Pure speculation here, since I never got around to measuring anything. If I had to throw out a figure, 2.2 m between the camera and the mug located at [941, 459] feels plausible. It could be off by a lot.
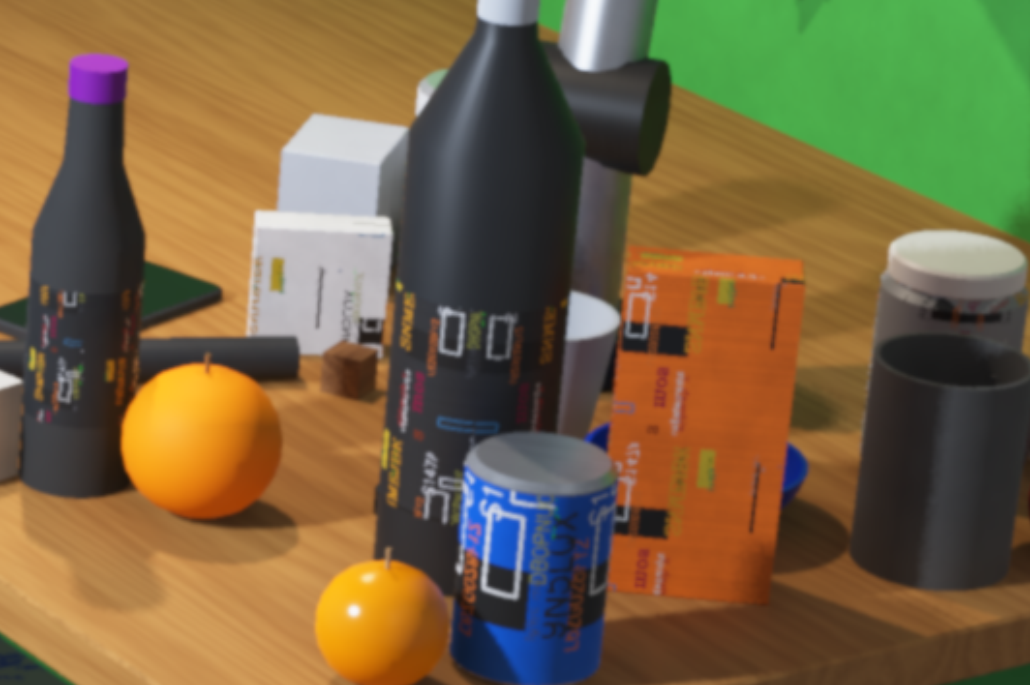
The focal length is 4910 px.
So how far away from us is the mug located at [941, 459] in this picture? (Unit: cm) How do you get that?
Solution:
Physical span: about 13.9 cm
Edges: (929, 590), (961, 334)
Apparent span = sqrt((961 - 929)^2 + (590 - 334)^2) = 258 px
Distance = focal length * physical span / apparent span = 4910 * 13.9 / 258 = 264.5 cm
